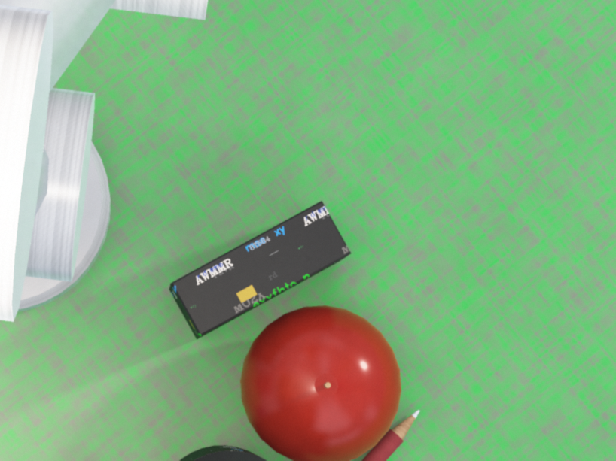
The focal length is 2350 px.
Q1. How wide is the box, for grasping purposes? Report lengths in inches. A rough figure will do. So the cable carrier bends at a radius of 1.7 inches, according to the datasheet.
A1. Approx. 1 inch.

